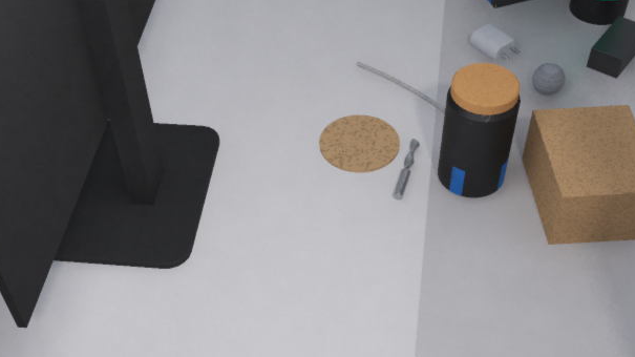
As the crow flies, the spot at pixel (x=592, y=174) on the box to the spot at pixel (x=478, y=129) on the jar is 12.6 centimetres.
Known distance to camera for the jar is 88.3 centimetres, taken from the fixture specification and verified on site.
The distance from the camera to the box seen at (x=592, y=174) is 88 centimetres.
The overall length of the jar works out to 14.8 centimetres.
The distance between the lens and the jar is 88.3 centimetres.
